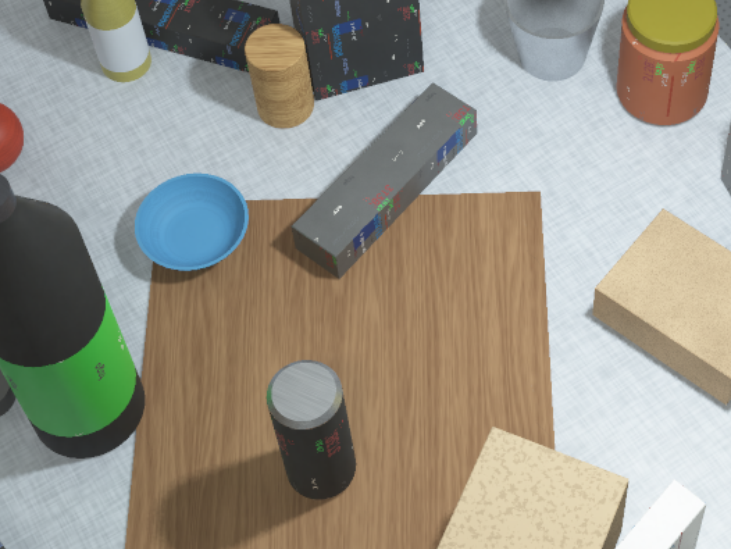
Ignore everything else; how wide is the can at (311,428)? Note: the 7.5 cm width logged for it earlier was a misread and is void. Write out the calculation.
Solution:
Distance ≈ 117.8 cm
Opposite edges: (277, 438), (347, 421)
Span in pixels = √((347 − 277)² + (438 − 421)²) = 72 px
Focal length ≈ 1680 px
Real span = distance × span in pixels ÷ focal length = 117.8 × 72 ÷ 1680 = 5.0 cm
